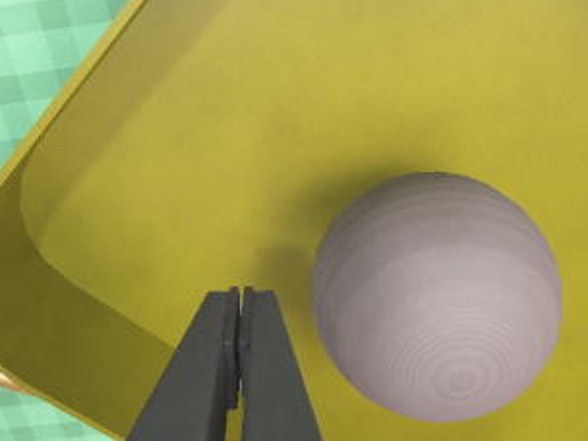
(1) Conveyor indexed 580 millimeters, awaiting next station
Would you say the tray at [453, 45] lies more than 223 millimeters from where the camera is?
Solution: No.
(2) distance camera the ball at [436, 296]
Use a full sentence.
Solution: The ball at [436, 296] is at a depth of 146 millimeters.
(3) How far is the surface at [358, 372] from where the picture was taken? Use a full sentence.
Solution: Relative to the camera, the surface at [358, 372] sits at a depth of 161 millimeters.
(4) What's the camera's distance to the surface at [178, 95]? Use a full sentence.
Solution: The depth at the surface at [178, 95] is 182 millimeters.
